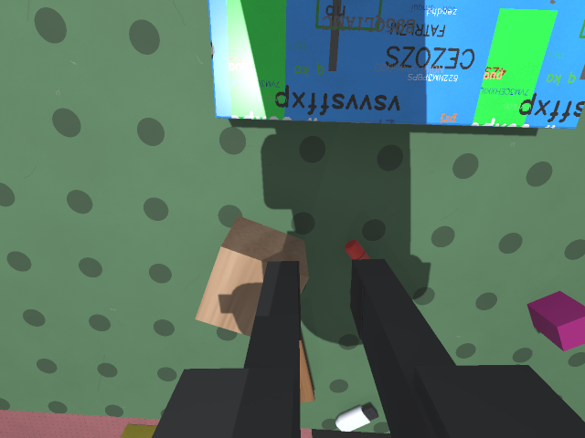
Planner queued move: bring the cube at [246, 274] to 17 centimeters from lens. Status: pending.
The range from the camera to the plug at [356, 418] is 23.1 centimeters.
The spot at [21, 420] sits 124.7 centimeters from the camera.
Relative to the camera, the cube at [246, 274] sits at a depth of 13.7 centimeters.
